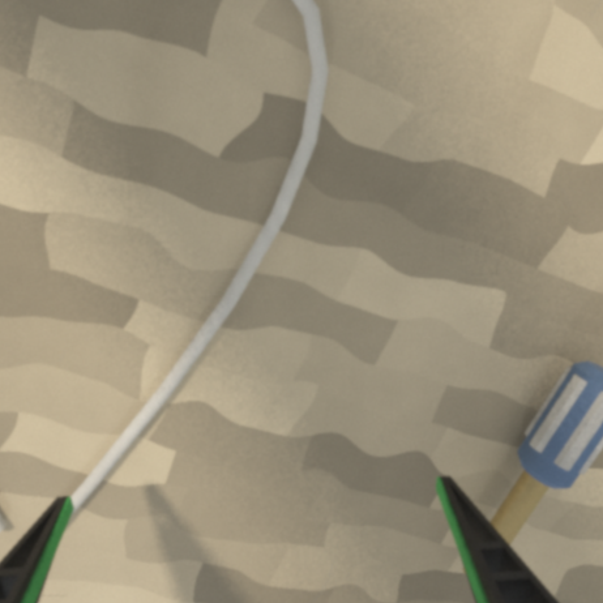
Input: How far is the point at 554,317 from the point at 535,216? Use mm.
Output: About 39 millimeters.
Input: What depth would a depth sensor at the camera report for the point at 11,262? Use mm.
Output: About 149 millimeters.
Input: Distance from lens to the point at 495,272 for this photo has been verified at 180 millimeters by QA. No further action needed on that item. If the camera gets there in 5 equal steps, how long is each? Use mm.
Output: 36 millimeters.
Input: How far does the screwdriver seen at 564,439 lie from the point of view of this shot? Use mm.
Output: About 188 millimeters.
